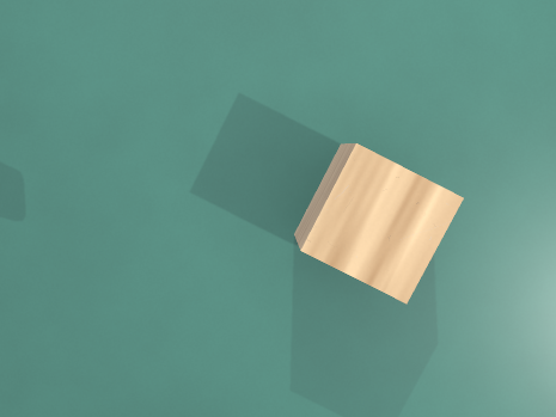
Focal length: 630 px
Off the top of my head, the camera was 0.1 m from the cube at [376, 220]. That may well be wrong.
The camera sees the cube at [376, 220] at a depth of 0.2 m.
